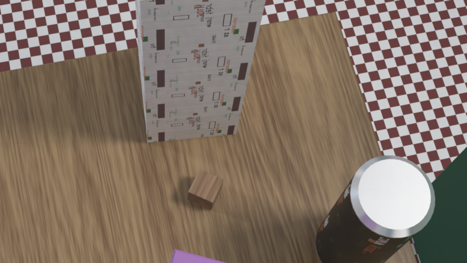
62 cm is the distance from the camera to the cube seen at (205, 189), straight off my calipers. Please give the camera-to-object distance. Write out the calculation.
Depth ≈ 62.0 cm (as stated)
So the depth is 62.0 cm.
